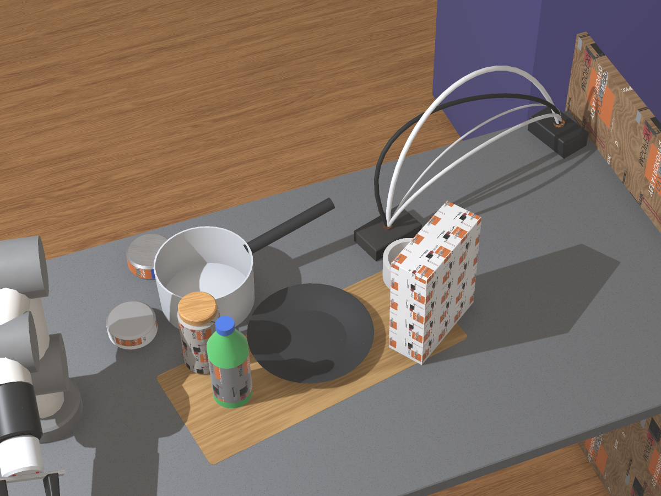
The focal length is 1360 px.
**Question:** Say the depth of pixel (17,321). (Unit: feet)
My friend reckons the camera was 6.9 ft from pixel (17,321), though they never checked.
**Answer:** approx. 6.5 ft

